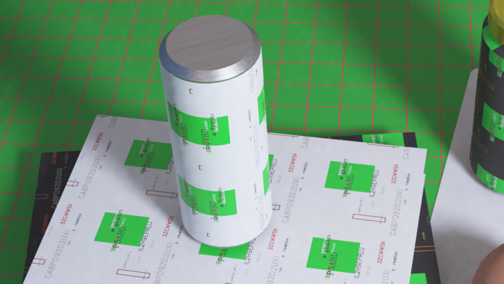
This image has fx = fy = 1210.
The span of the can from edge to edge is 5 centimetres.
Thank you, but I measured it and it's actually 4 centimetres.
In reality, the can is 4 centimetres wide.
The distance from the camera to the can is 48 centimetres.
